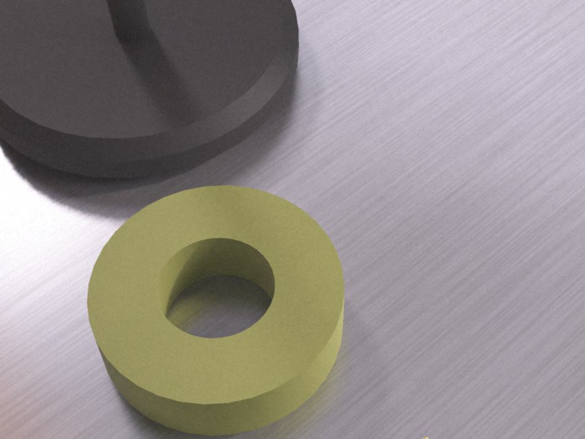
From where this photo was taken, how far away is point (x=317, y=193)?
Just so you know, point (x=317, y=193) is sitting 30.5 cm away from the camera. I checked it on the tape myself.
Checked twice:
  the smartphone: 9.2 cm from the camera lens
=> That's 30.5 cm.
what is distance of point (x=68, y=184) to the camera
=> It's 30.9 cm away.
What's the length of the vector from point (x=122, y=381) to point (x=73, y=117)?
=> I get 9.1 cm.
